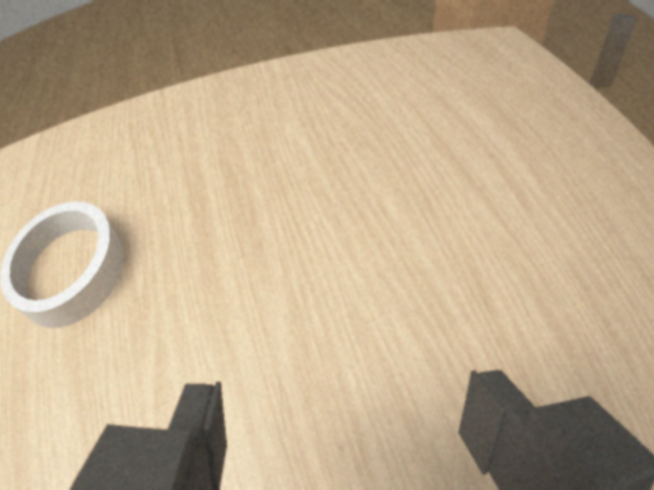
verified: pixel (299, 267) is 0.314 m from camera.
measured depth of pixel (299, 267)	0.314 m
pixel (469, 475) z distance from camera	0.222 m
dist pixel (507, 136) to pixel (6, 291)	0.492 m
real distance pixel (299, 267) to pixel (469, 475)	0.191 m
